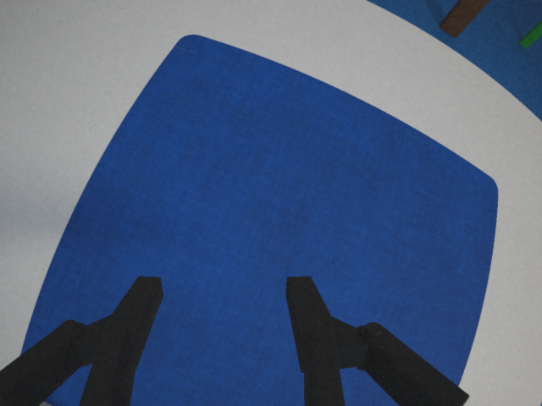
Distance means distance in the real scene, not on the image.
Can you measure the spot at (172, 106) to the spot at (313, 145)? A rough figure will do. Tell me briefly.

Around 8 cm, point to point.

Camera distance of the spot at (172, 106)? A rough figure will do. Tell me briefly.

16 cm, roughly.

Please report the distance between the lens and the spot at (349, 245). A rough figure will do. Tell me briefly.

16 cm, roughly.

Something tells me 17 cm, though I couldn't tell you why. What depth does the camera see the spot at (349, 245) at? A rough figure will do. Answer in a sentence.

It's about 16 cm away.

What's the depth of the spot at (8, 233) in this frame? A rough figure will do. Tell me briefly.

13 cm or so.

